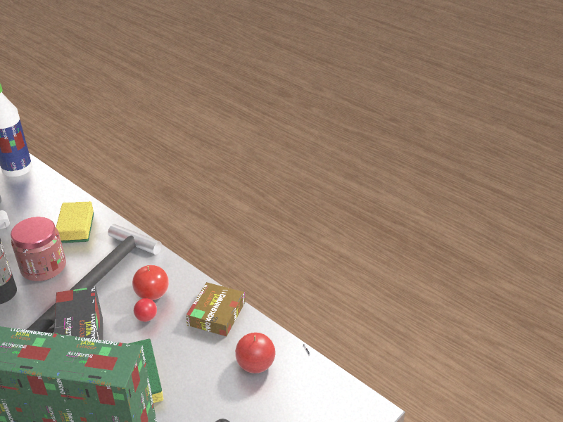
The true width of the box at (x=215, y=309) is 7.9 cm.
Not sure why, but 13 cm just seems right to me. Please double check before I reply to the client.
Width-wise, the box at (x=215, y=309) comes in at 7.9 cm.
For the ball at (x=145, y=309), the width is 3.8 cm.
